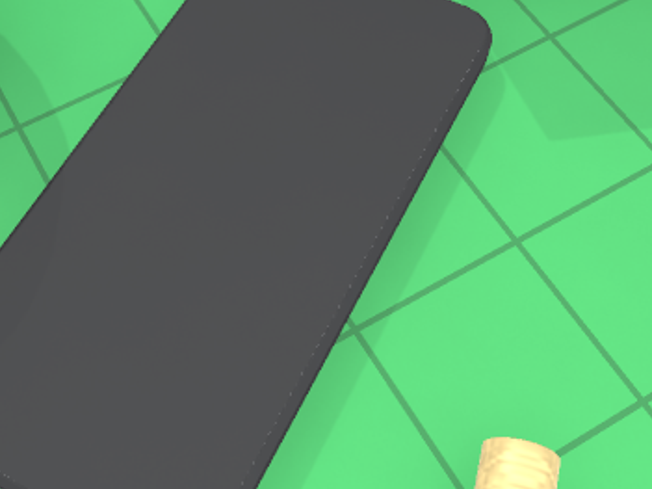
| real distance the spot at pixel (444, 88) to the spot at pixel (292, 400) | 0.082 metres |
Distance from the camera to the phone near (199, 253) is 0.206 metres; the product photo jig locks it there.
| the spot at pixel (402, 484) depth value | 0.195 metres |
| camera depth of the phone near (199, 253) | 0.206 metres |
